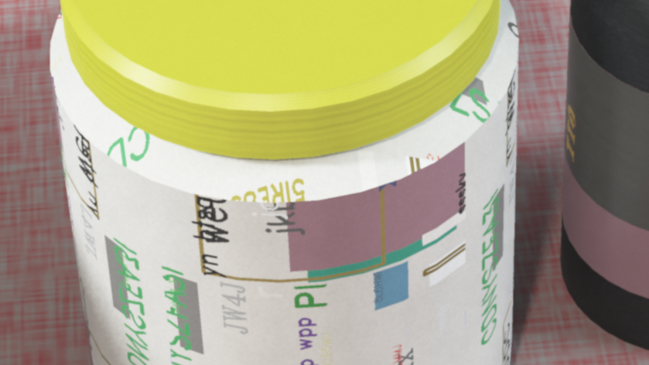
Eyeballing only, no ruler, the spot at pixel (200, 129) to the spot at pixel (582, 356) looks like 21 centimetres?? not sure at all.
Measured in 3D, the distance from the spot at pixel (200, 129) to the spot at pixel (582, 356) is 13 centimetres.
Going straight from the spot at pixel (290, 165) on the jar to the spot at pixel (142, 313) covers 5 centimetres.
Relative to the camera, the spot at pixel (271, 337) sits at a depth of 48 centimetres.
